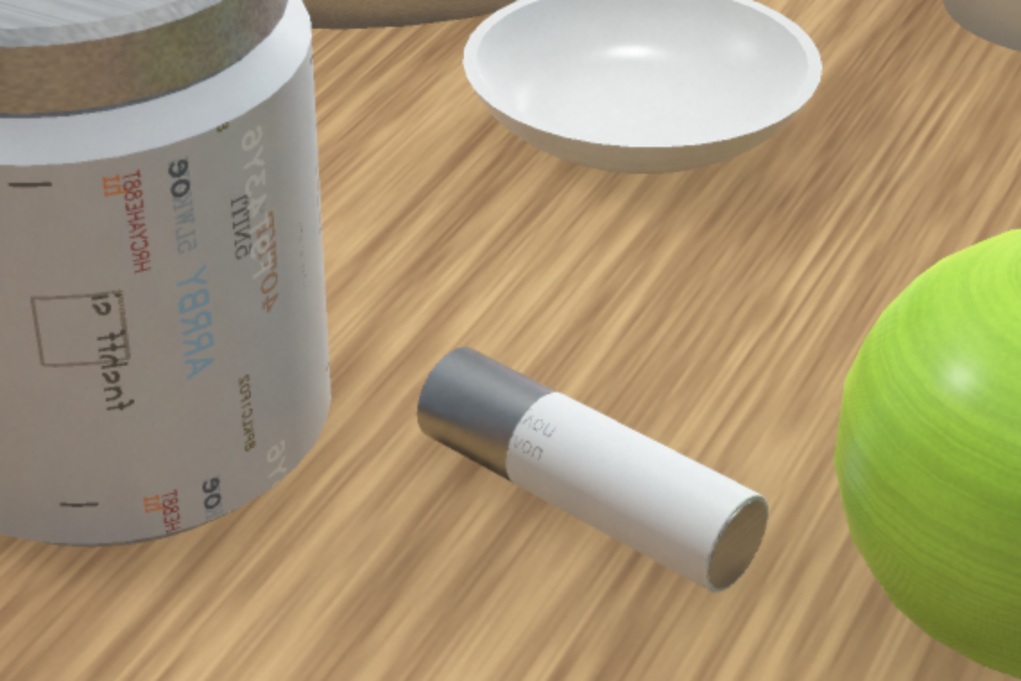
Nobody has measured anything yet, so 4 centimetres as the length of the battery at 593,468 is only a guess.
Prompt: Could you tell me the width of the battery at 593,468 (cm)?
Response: 1.8 cm

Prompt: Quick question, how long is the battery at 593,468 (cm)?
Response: 6.7 cm

